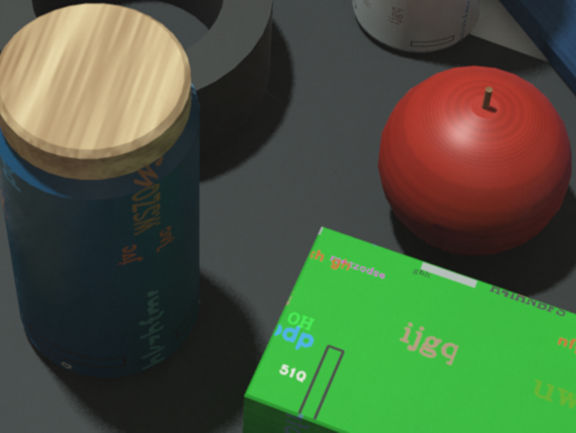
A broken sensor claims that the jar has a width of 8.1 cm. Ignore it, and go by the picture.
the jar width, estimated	6.5 cm
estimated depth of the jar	54 cm
